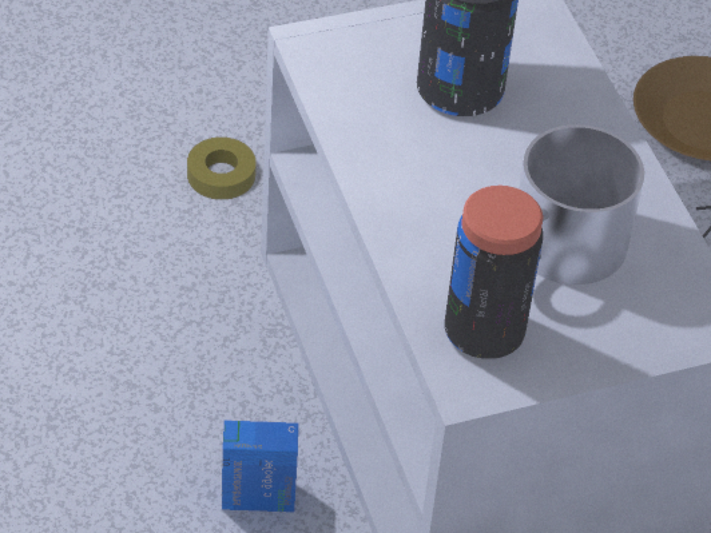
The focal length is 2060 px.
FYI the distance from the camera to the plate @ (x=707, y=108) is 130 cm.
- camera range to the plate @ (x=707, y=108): 130 cm
